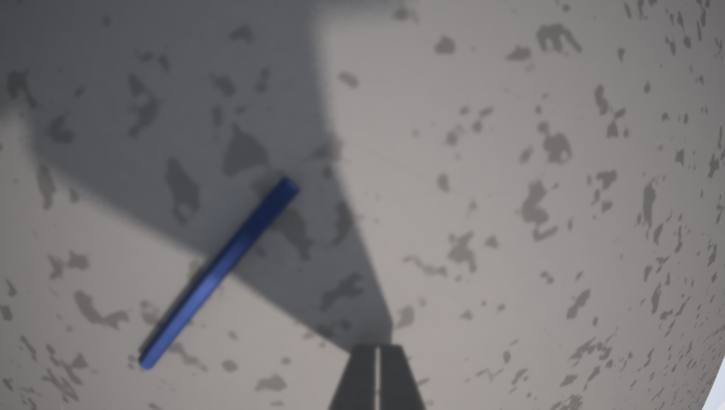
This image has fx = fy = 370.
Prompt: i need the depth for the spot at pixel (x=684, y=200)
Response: Approx. 4.5 inches.

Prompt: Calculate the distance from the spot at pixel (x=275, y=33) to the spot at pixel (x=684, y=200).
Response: Approx. 6.5 inches.

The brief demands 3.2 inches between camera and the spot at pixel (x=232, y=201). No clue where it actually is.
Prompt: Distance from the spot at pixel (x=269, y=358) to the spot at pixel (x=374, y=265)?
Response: Approx. 1.5 inches.

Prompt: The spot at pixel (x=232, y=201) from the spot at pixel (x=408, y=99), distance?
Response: Approx. 1.8 inches.

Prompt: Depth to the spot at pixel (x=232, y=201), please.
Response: Approx. 3.1 inches.

